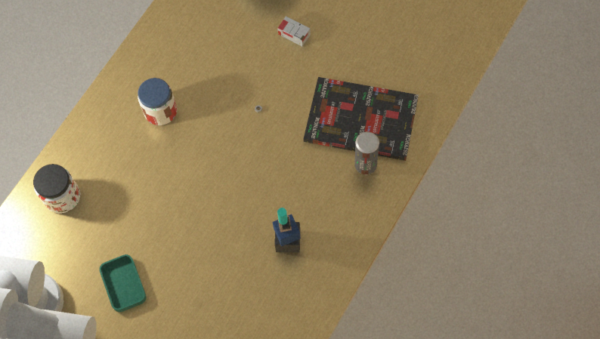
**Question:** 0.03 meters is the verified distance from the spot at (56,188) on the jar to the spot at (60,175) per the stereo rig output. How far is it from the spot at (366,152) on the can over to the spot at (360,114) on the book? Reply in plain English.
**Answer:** I get 0.18 meters.

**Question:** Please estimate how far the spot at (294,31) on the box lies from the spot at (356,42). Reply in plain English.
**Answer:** Straight line: 0.15 meters.

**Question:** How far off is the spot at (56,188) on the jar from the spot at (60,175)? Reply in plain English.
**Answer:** It comes to 0.03 meters.

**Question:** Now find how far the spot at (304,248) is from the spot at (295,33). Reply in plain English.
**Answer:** 0.51 meters

